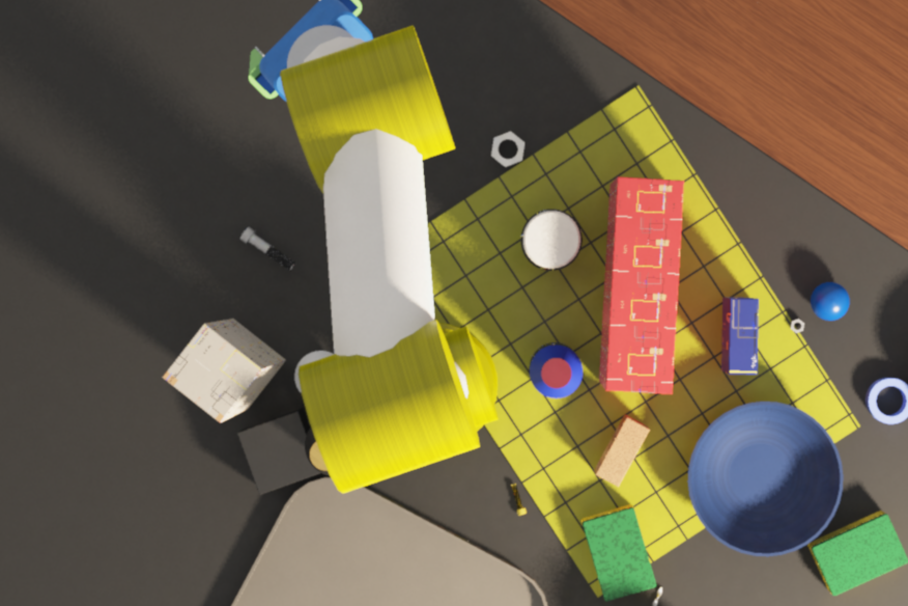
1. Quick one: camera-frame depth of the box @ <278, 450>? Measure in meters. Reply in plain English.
2.05 m.
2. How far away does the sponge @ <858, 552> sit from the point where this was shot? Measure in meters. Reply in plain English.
The sponge @ <858, 552> sits about 2.07 m away.
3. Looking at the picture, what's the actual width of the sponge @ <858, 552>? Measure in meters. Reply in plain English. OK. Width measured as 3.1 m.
It looks closer to 0.06 m, so I'd double-check that 3.1 m.
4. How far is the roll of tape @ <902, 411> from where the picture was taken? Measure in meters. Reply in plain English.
Close to 2.08 m.
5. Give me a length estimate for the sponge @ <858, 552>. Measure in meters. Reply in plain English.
Probably 0.09 m.
